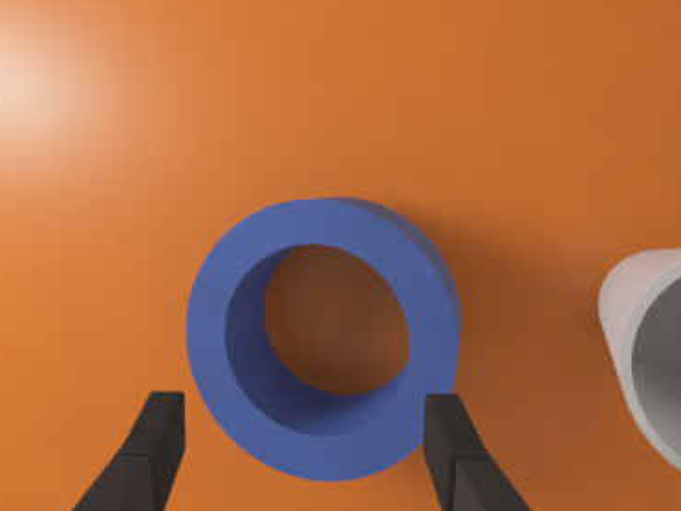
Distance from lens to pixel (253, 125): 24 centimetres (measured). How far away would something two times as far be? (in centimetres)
48 centimetres
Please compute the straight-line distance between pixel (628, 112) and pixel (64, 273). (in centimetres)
23.9 centimetres
